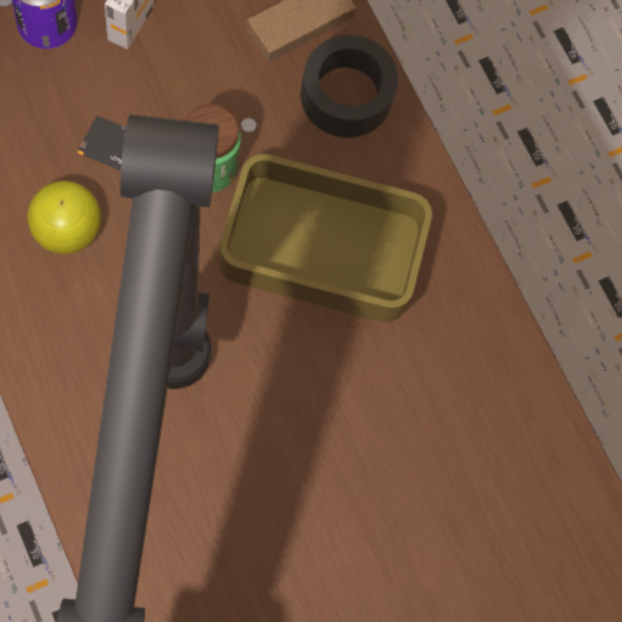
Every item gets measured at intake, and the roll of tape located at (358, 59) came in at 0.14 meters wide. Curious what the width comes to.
0.14 meters
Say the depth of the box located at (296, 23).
about 2.29 meters
